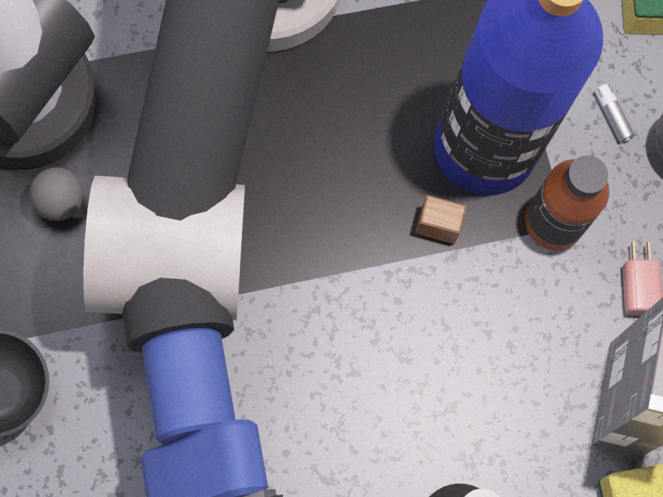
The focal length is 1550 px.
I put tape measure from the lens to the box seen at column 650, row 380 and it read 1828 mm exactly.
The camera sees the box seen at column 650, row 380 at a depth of 1828 mm.
